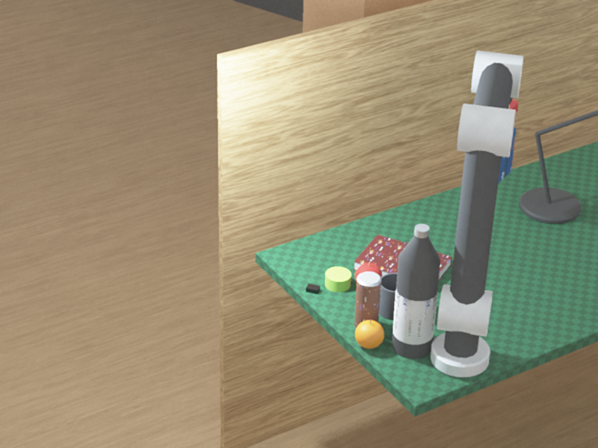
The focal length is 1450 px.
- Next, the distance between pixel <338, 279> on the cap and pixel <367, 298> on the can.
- 0.18 m
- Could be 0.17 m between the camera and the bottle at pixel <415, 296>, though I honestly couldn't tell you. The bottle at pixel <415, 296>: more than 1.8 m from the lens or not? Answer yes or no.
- yes
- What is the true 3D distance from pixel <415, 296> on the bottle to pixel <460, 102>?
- 0.9 m
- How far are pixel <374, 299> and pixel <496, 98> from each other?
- 0.52 m
